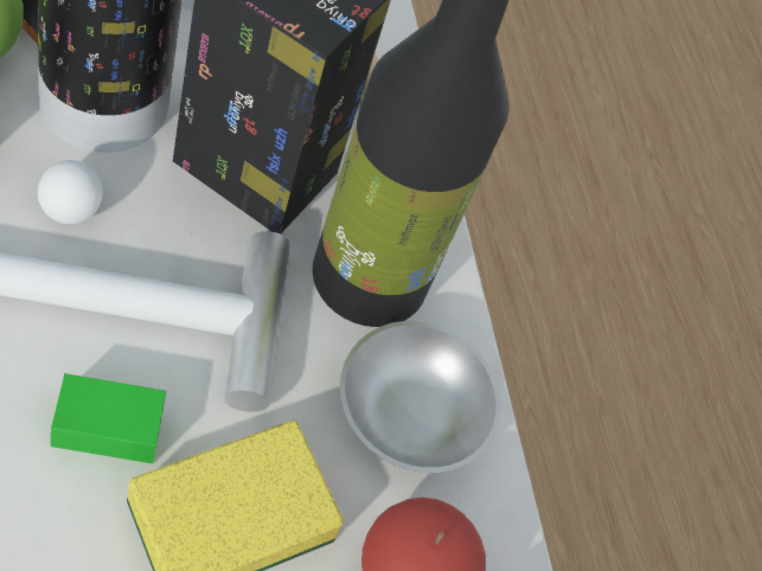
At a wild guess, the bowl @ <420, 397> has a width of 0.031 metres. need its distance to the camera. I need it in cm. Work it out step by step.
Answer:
Actual size ≈ 9.5 cm
Opposite edges: (361, 338), (478, 454)
Size in pixels = √((478 - 361)² + (454 - 338)²) = 165 px
Focal length ≈ 1300 px
Distance = focal length × actual size / size in pixels = 1300 × 9.5 / 165 = 74.8 cm
